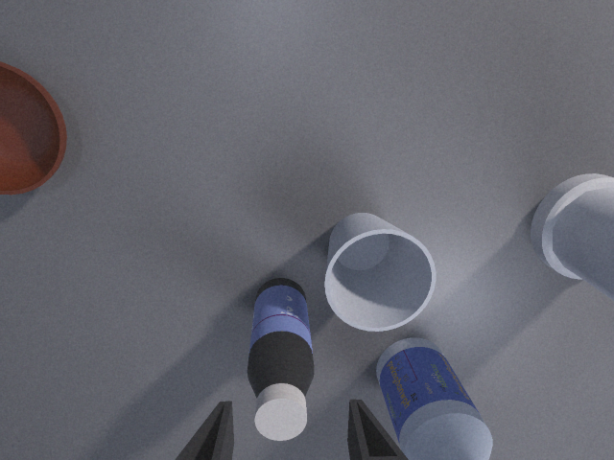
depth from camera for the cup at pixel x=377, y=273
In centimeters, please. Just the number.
36.6
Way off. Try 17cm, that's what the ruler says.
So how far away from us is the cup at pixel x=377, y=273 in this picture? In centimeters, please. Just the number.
17
